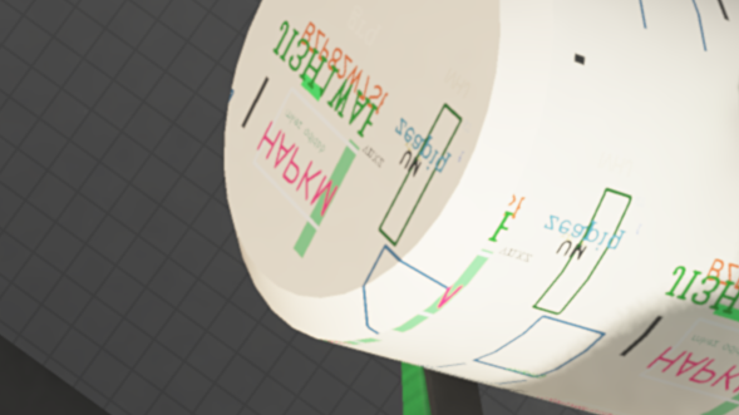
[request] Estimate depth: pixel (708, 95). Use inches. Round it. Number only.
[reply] 22
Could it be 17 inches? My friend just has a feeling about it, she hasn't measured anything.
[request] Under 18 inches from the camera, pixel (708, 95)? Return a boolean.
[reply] false
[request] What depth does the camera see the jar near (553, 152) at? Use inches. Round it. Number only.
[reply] 22
